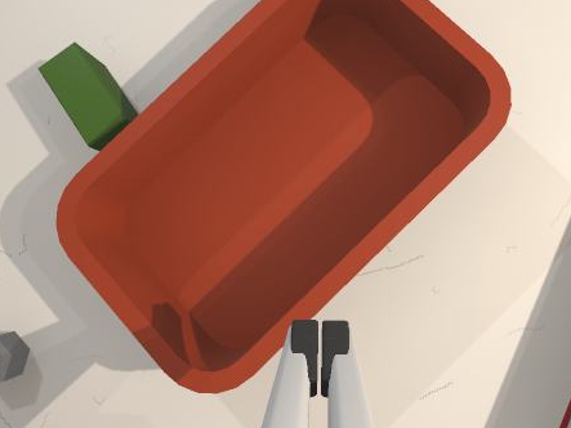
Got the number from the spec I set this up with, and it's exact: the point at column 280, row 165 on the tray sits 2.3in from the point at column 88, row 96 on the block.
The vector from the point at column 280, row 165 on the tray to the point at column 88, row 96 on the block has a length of 2.3in.
